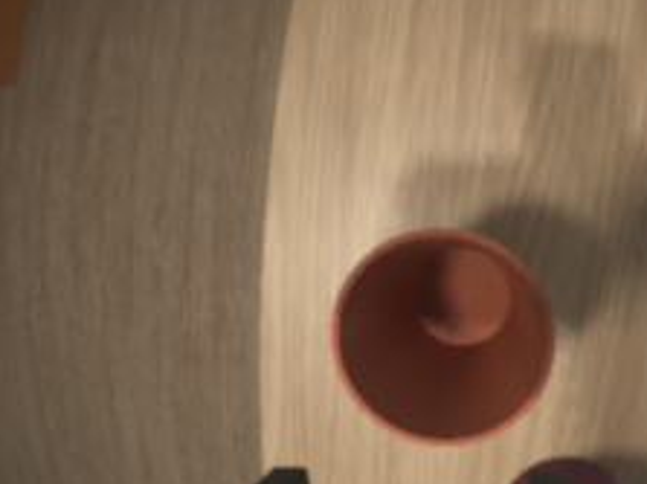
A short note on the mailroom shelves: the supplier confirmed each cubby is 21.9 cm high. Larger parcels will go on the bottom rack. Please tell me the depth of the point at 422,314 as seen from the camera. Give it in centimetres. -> Estimated at 29.2 cm.
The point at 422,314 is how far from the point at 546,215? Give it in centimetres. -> Approximately 9.2 cm.
